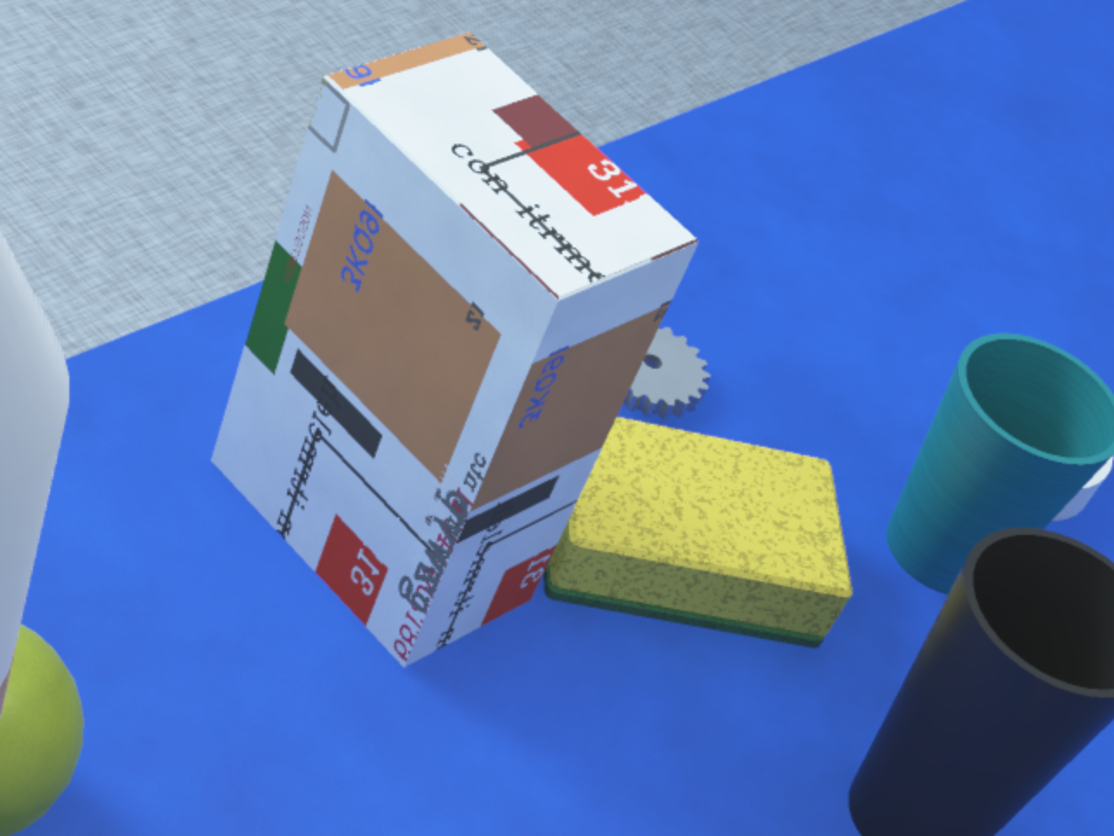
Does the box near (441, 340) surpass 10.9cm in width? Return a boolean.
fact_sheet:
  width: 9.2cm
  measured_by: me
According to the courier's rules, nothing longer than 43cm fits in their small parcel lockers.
False
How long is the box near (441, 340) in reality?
13.5cm
